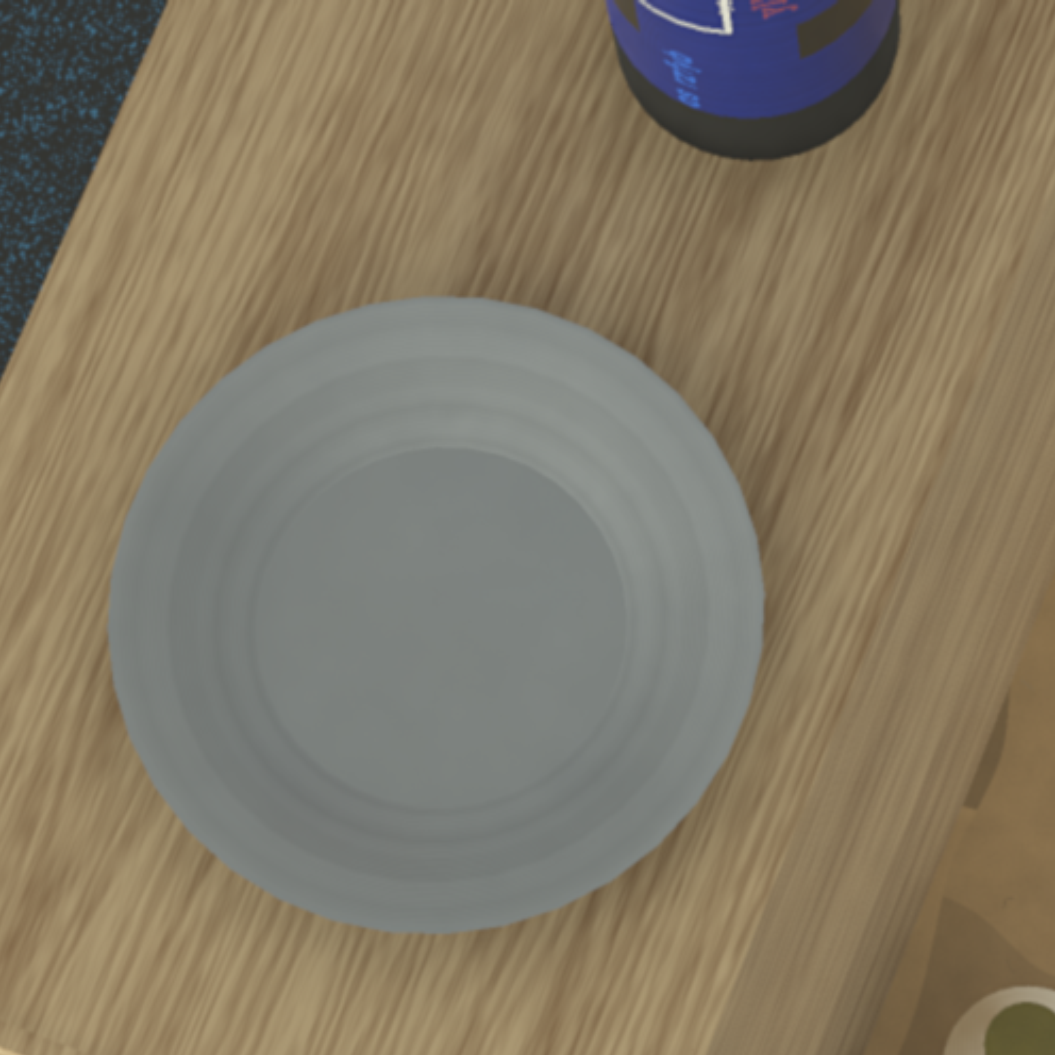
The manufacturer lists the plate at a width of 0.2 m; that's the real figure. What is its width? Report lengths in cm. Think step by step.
True size = 20.0 cm, as given
So the width is 20.0 cm.
